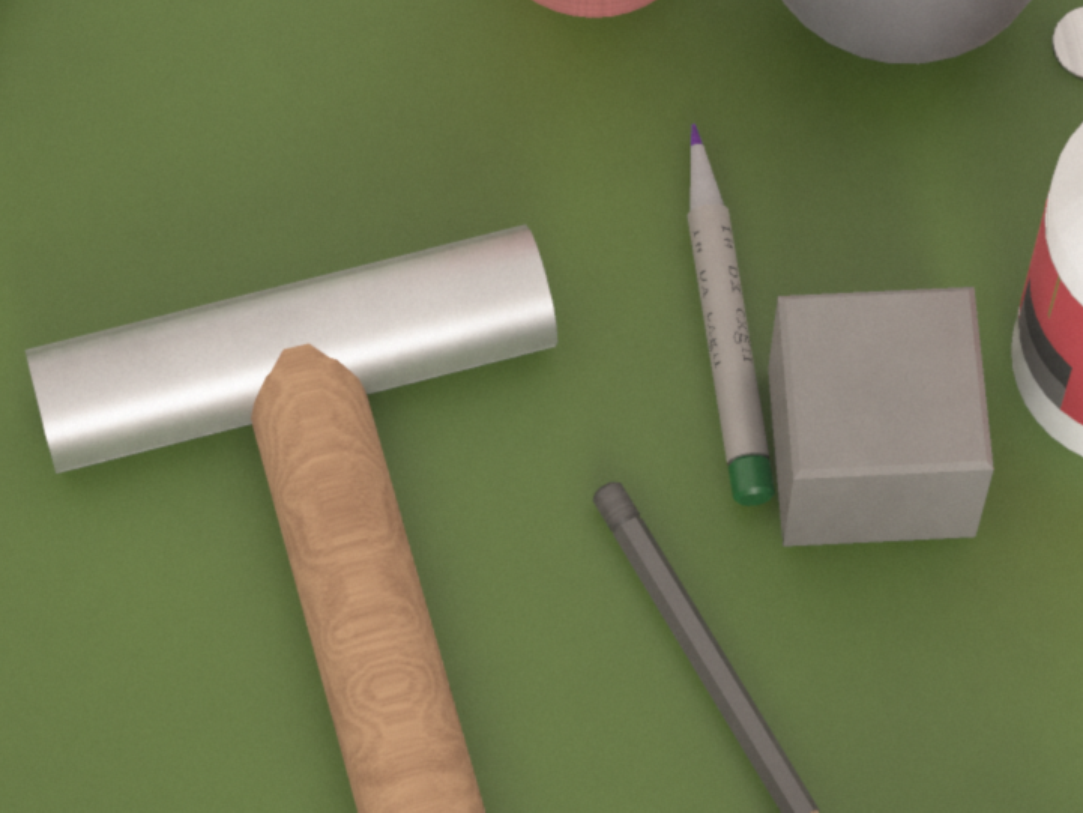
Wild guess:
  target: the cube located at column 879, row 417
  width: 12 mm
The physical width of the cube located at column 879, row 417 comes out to 44 mm.
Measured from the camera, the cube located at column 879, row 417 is 879 mm away.
